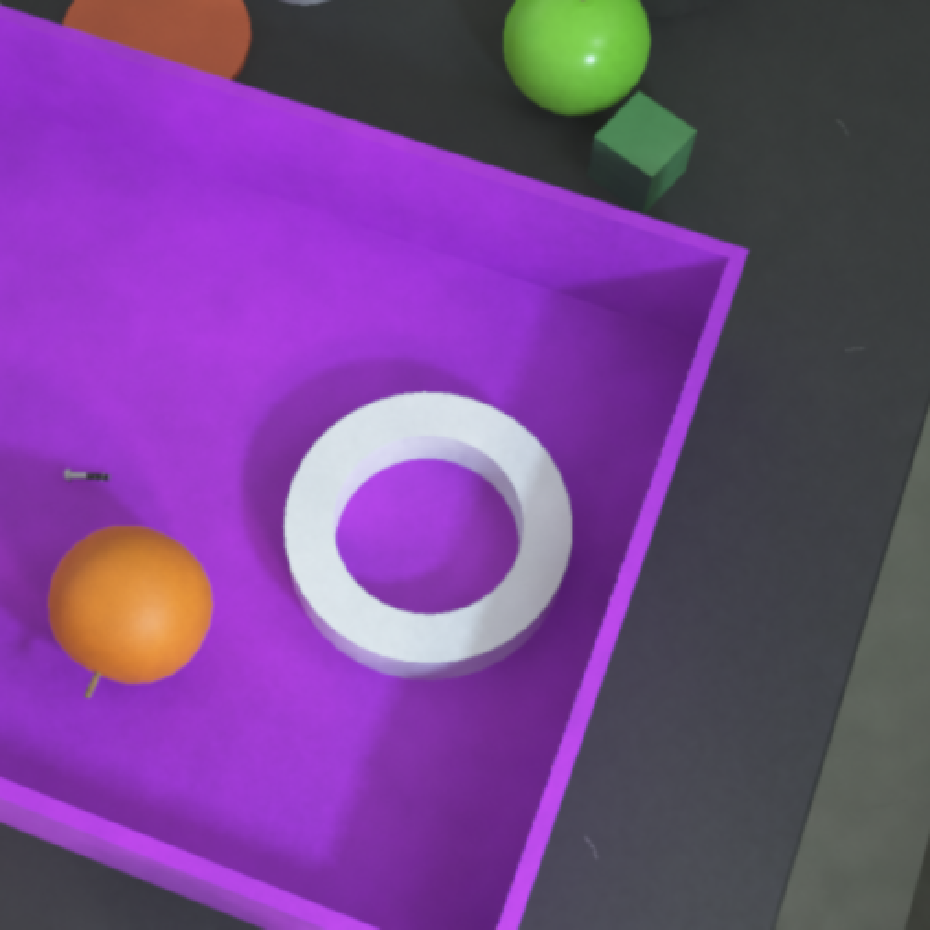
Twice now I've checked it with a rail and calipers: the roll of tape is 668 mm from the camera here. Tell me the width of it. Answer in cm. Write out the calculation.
Distance ≈ 66.8 cm (as stated)
Edge pixels: (285, 536), (570, 536)
Size in pixels = 570 − 285 = 285 px
Focal length ≈ 1690 px
True size = distance × size in pixels / focal length = 66.8 × 285 / 1690 = 11.3 cm
